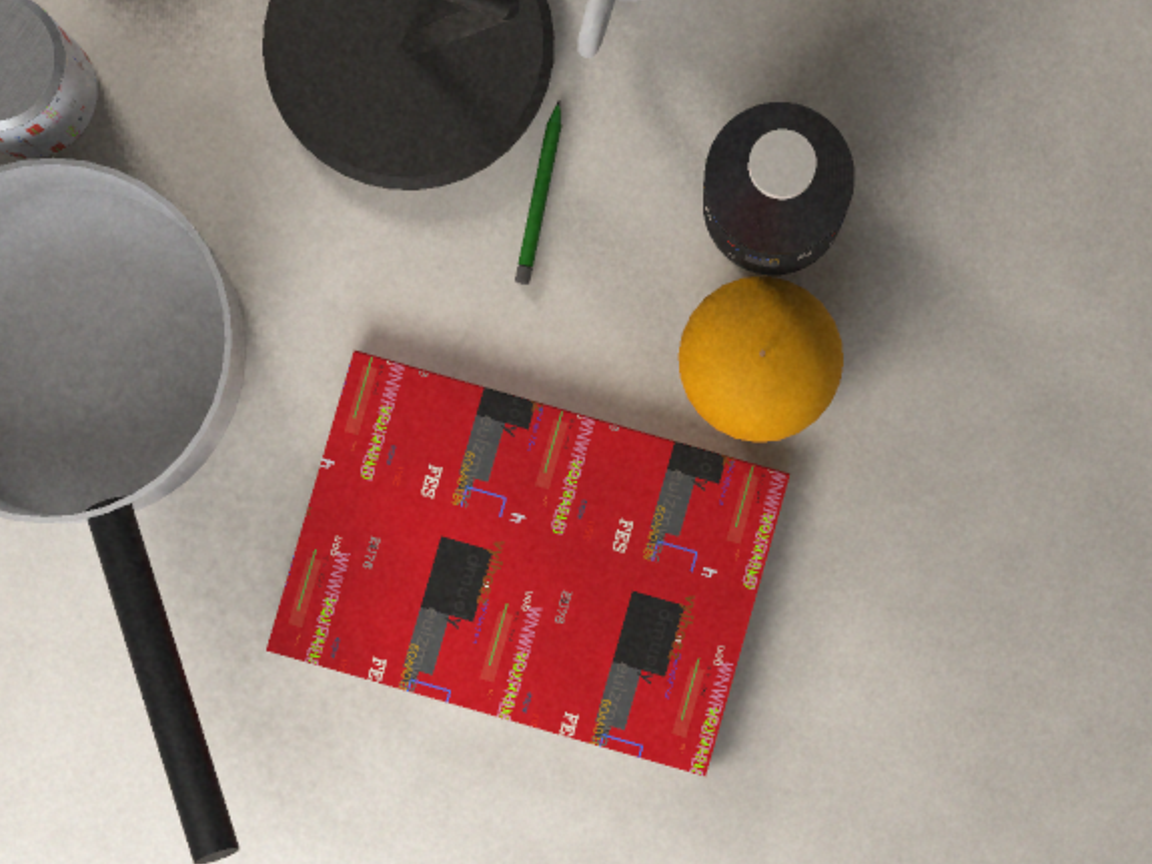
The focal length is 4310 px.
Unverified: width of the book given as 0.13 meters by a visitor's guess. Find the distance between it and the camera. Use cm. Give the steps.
Physical size ≈ 14.9 cm
Edges: (486, 711), (572, 411)
Size in the image = sqrt((572 - 486)^2 + (711 - 411)^2) = 312 px
Depth = focal length * physical size / size in the image = 4310 * 14.9 / 312 = 205.8 cm
